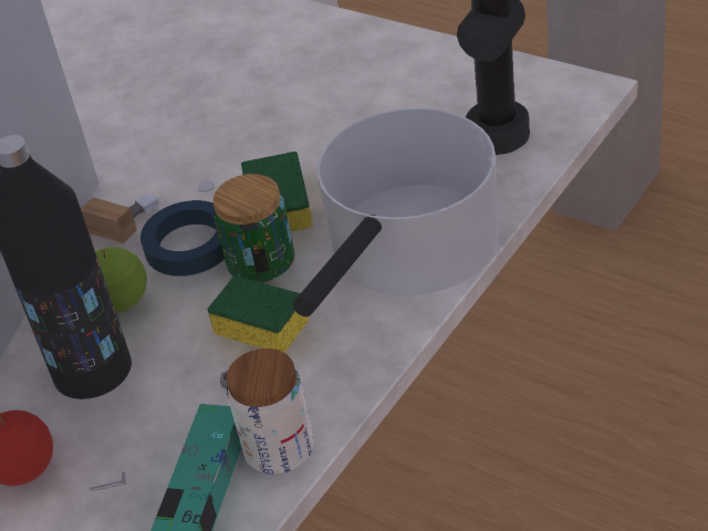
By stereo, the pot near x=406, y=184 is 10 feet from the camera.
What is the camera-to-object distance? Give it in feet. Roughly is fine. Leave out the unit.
10
